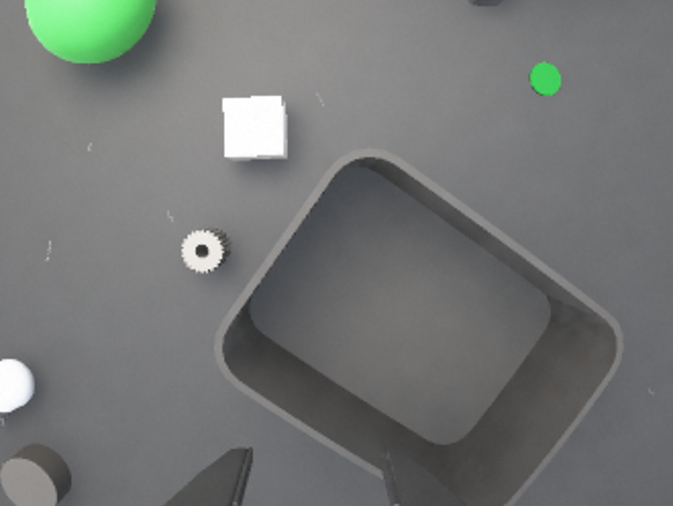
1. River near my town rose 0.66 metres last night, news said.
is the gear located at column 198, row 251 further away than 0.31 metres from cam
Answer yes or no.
no
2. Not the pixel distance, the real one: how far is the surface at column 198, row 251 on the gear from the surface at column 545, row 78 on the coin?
around 0.201 metres
